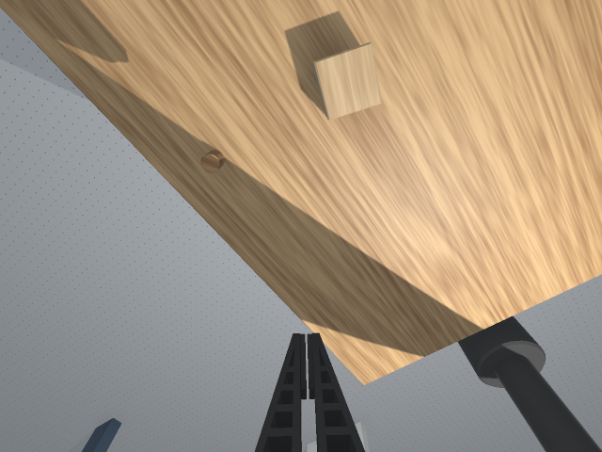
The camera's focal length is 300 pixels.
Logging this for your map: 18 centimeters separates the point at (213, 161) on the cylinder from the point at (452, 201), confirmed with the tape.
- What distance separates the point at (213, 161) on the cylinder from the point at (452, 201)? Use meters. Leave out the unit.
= 0.18
